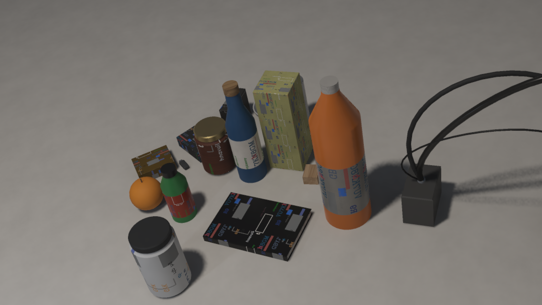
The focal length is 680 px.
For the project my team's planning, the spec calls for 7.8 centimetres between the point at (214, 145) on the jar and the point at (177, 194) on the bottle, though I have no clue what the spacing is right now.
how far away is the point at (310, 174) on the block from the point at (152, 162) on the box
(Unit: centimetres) About 35.3 centimetres
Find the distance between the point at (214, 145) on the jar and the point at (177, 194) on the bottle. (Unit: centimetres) About 13.9 centimetres
